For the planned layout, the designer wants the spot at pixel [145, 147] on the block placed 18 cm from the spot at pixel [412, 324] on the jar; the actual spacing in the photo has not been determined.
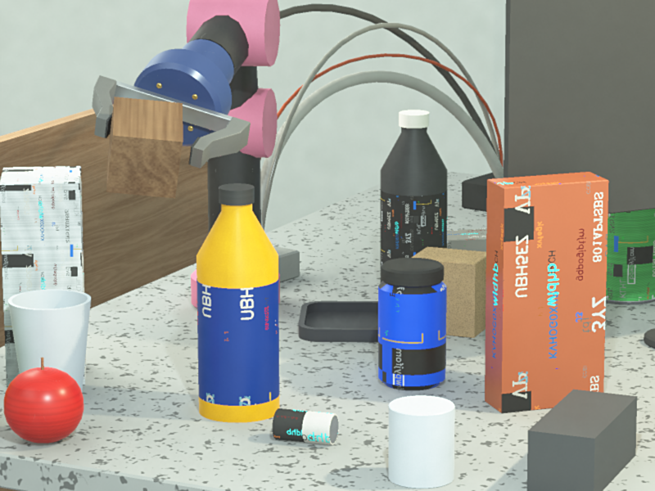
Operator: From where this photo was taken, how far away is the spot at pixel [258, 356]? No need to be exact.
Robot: 210 cm
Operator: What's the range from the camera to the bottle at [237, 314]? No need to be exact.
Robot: 209 cm
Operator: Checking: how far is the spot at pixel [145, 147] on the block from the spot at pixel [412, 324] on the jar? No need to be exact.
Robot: 29 cm
